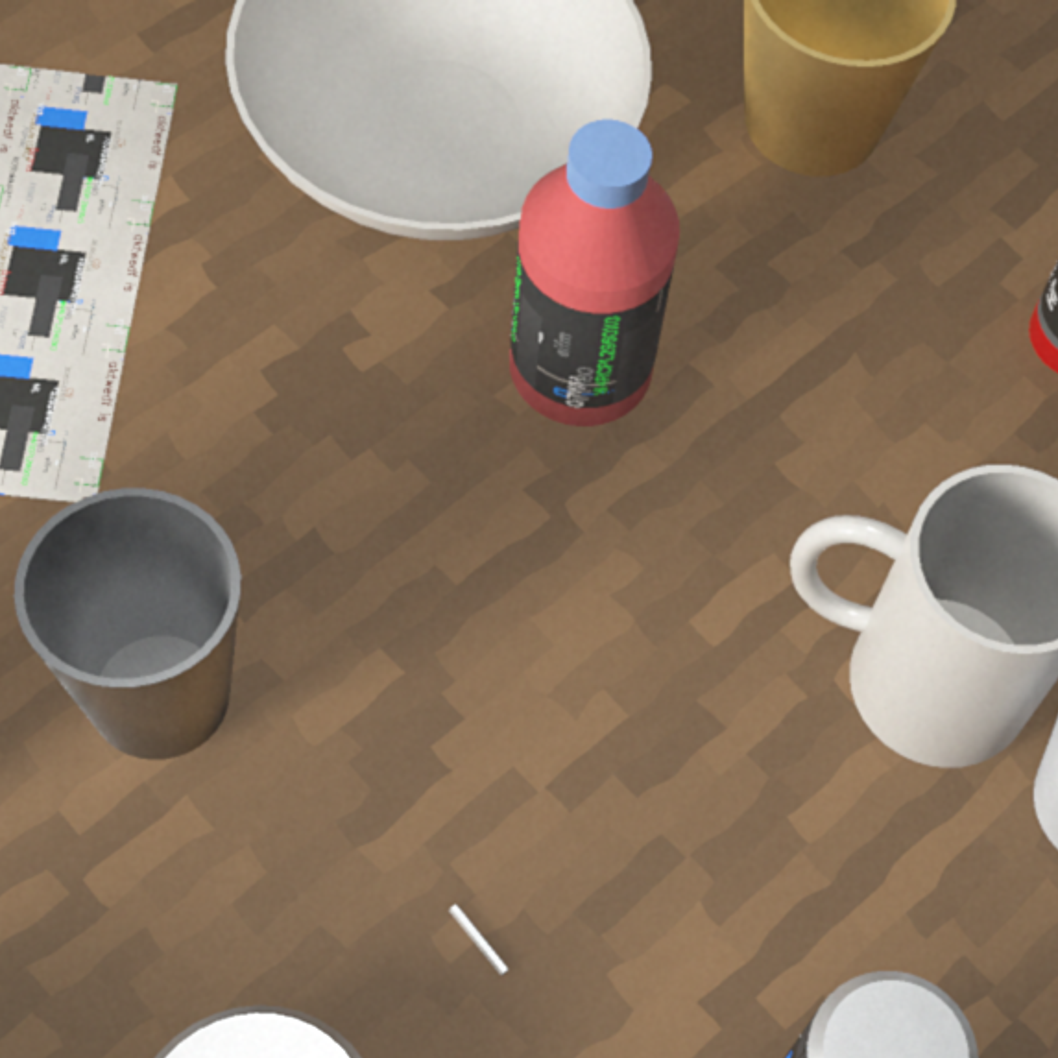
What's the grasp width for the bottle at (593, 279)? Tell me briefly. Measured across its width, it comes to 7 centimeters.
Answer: According to the information above, 7 centimeters.
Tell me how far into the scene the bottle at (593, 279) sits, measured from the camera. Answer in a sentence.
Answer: The camera is 93 centimeters from the bottle at (593, 279).
